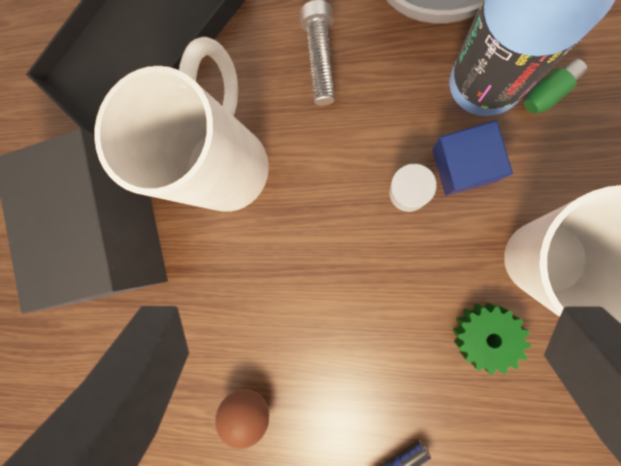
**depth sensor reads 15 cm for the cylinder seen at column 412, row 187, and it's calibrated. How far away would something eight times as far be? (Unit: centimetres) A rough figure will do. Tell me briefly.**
Going by the figure you gave, it's 120 cm.

